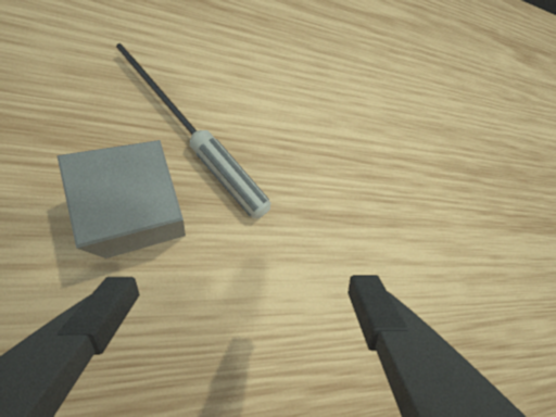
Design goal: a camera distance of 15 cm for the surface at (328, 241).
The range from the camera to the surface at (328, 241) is 18.2 cm.
